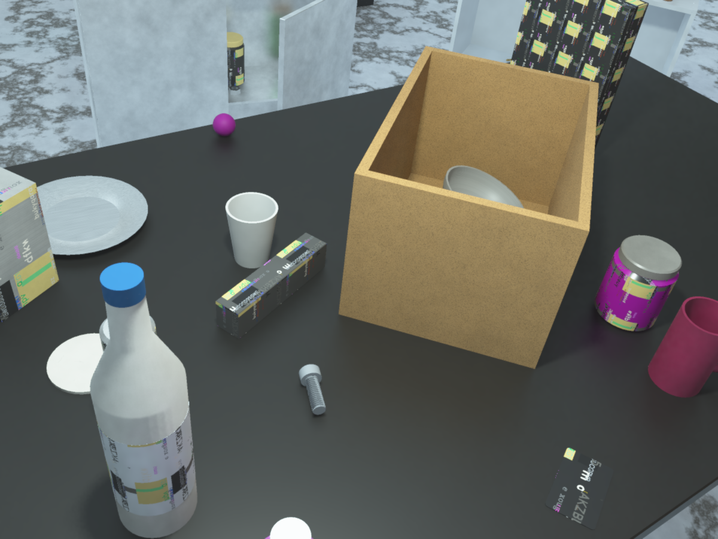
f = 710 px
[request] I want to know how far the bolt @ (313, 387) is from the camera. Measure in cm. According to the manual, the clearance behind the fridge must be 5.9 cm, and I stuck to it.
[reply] 80.6cm.
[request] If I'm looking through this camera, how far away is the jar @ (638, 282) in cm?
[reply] 90.1cm.
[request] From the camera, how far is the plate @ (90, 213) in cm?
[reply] 102.7cm.
